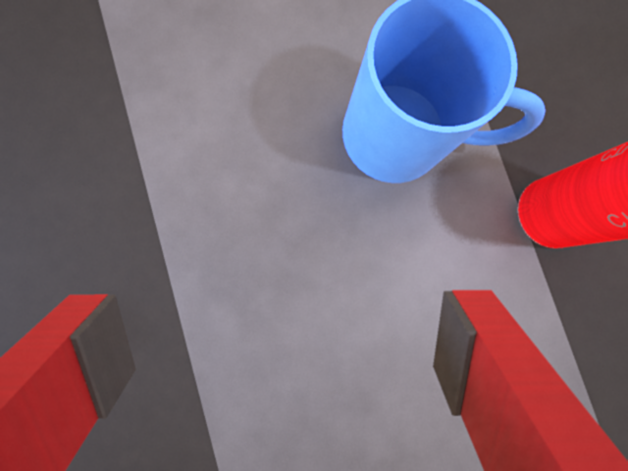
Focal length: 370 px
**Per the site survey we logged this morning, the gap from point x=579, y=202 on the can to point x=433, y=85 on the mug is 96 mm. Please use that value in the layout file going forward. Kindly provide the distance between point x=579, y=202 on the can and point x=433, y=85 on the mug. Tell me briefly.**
Based on your figure, 96 mm.

